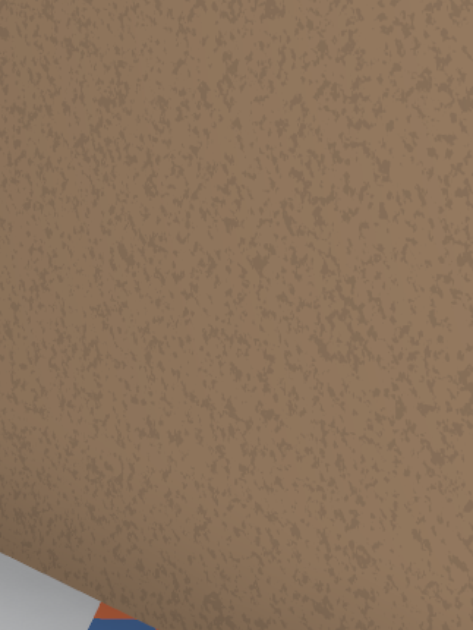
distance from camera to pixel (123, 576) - 472 millimeters.
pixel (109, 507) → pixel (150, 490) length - 18 millimeters.
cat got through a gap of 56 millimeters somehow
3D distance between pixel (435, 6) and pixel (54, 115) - 125 millimeters.
